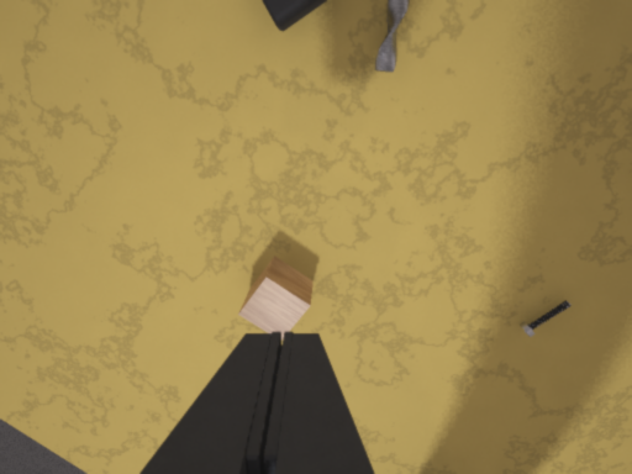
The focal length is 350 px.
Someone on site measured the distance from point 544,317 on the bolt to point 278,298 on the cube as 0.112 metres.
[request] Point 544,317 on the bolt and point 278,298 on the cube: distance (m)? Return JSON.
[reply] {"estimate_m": 0.112}
